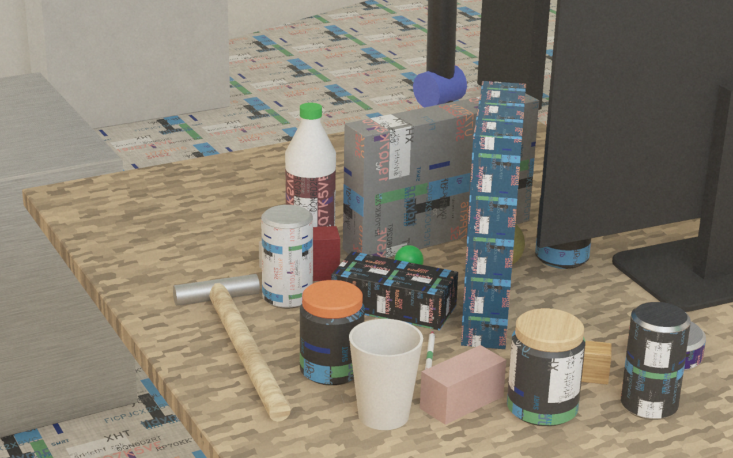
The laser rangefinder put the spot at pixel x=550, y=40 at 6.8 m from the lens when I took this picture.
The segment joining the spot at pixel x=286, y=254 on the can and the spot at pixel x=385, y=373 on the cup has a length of 0.39 m.
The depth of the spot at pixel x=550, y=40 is 6.8 m.
